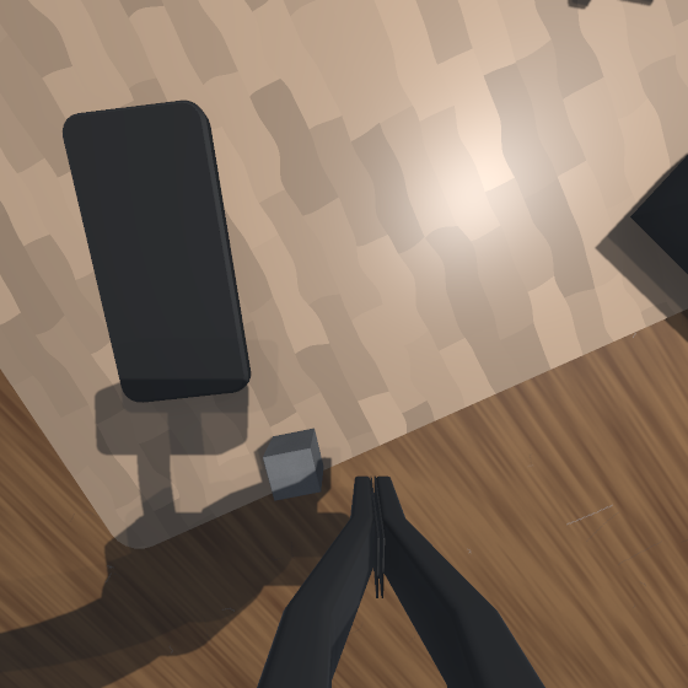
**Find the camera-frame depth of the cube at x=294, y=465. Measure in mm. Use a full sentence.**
The cube at x=294, y=465 sits 158 mm from the camera.

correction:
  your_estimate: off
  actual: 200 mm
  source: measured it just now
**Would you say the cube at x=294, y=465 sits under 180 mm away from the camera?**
No

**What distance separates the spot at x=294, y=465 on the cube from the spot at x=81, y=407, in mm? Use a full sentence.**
Going straight from the spot at x=294, y=465 on the cube to the spot at x=81, y=407 covers 162 mm.

